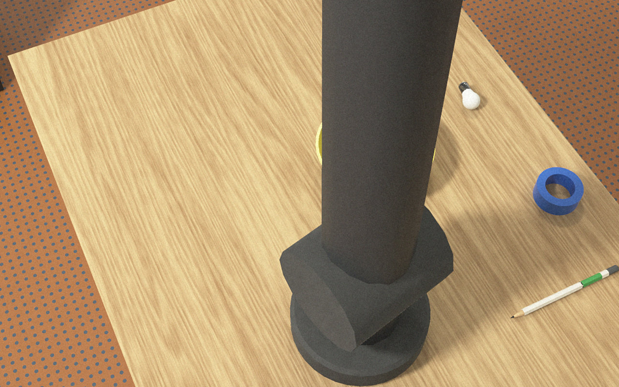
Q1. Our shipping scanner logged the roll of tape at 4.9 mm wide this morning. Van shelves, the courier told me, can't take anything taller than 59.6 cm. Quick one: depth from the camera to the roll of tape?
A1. The camera is 92.2 cm from the roll of tape.

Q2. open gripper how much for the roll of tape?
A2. About 4.9 cm, going by the photo. Is 4.9 mm a typo?

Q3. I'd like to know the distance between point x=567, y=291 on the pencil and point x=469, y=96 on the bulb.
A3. About 25.3 cm.

